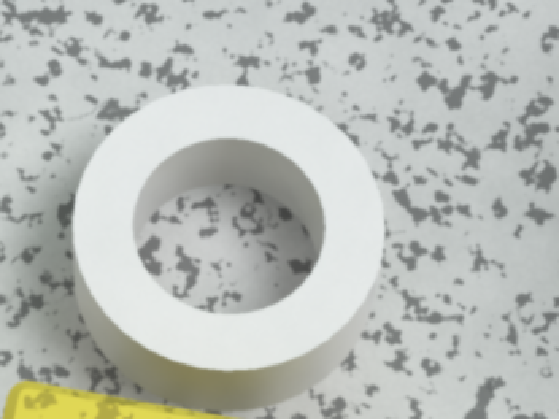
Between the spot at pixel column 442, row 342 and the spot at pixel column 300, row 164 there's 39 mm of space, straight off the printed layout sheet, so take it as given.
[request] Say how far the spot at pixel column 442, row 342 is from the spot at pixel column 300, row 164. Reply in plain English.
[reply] Straight-line distance, the spot at pixel column 442, row 342 to the spot at pixel column 300, row 164: 39 mm.
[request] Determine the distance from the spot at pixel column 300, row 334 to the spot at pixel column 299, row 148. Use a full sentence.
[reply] From the spot at pixel column 300, row 334 to the spot at pixel column 299, row 148 it is 33 mm.
